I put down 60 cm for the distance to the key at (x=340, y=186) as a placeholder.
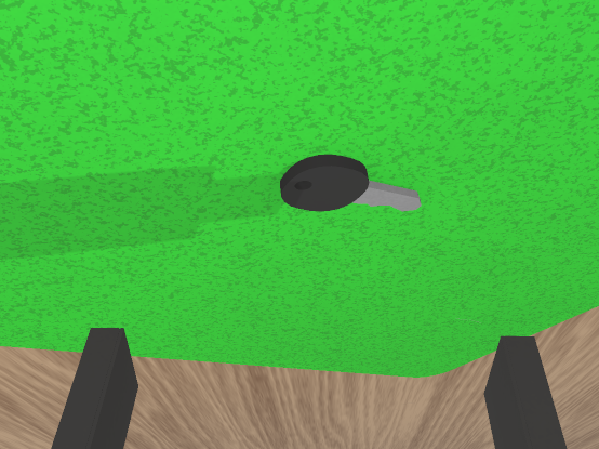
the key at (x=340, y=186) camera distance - 16.1 cm
